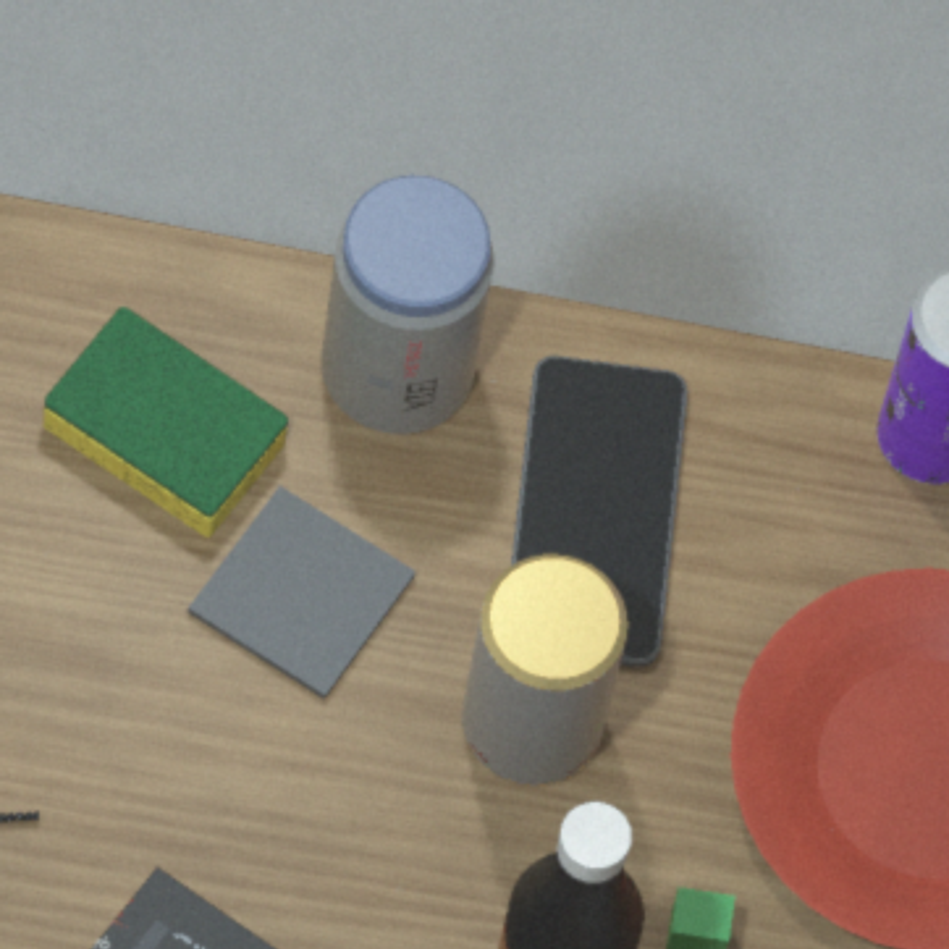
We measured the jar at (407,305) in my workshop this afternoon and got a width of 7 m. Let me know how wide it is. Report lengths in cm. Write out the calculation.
7 m can't be right, so I'll go by the picture.
Distance from the camera ≈ 334.0 cm
Edge pixels: (332, 294), (482, 314)
Size in the image = √((482 - 332)² + (314 - 294)²) = 151 px
Focal length ≈ 7320 px
Actual size = distance from the camera · size in the image / focal length = 334.0 · 151 / 7320 = 6.9 cm
